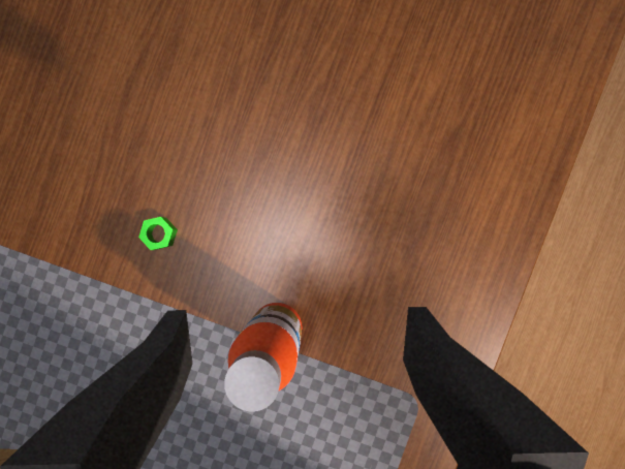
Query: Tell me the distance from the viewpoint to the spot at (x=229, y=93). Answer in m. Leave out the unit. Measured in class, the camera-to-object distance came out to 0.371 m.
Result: 0.371
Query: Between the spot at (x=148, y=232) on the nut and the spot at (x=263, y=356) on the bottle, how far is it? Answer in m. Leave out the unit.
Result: 0.185
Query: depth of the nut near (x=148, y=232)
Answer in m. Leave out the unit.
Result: 0.362
